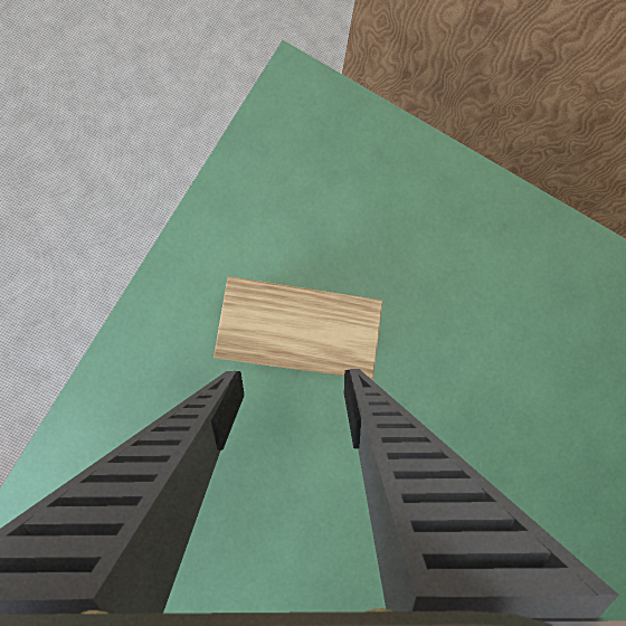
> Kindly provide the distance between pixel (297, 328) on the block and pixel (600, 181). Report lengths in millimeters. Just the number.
669
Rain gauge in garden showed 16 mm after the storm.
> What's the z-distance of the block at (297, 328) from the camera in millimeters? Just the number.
165
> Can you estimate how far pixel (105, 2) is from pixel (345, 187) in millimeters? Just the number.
1702
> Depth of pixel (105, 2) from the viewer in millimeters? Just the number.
1027
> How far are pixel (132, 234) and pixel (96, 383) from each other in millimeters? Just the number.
998
